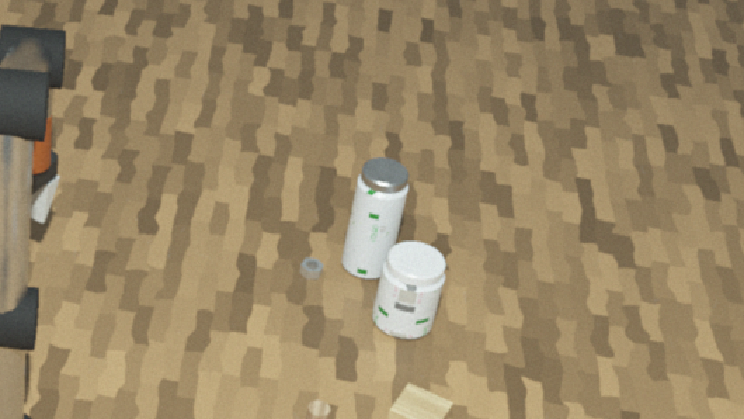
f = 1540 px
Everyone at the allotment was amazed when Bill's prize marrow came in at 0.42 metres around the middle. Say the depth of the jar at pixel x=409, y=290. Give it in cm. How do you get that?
Actual size ≈ 11.7 cm
Edges: (397, 337), (421, 243)
Apparent size = √((421 - 397)² + (337 - 243)²) = 97 px
Distance = focal length · actual size / apparent size = 1540 · 11.7 / 97 = 185.8 cm
